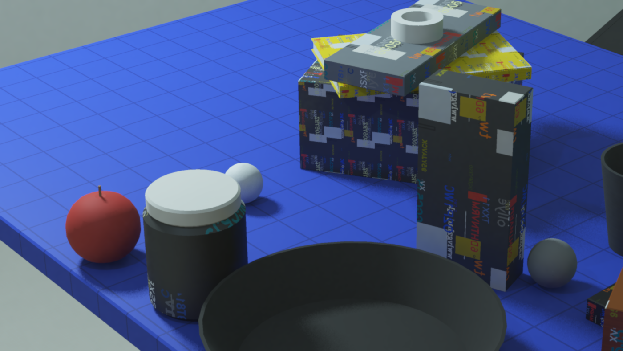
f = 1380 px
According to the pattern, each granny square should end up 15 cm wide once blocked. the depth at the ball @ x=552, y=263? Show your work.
Physical size ≈ 4.2 cm
Edges: (534, 245), (570, 281)
Apparent size = √((570 - 534)² + (281 - 245)²) = 51 px
Distance = focal length × physical size / apparent size = 1380 × 4.2 / 51 = 113.6 cm
